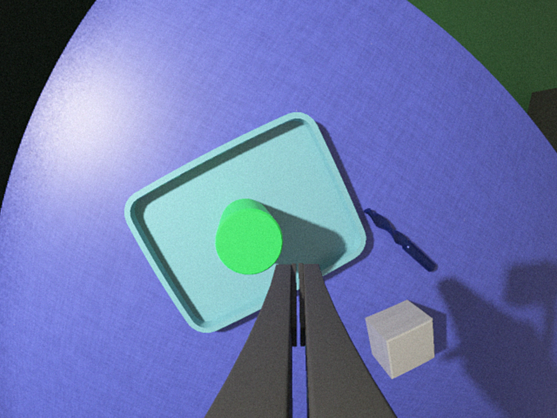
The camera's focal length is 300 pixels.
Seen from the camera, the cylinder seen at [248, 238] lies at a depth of 19.6 centimeters.
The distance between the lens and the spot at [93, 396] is 27.1 centimeters.
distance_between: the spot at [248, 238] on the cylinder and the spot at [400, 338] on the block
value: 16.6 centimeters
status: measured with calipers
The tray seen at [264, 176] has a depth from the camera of 24.6 centimeters.
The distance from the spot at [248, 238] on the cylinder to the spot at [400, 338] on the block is 16.6 centimeters.
